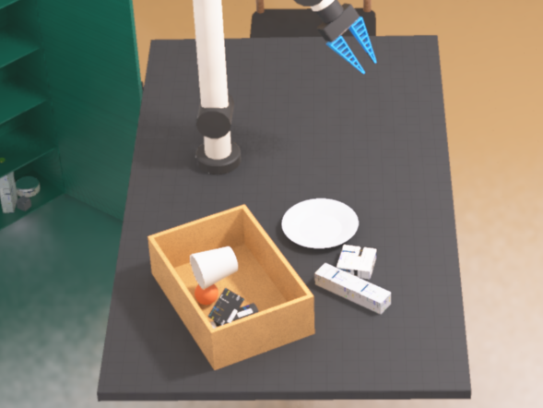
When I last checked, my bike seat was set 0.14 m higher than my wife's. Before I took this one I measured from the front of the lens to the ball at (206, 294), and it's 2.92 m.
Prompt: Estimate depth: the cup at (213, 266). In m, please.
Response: around 2.88 m

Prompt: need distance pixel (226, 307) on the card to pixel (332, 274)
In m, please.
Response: around 0.22 m

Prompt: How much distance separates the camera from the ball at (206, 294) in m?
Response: 2.92 m

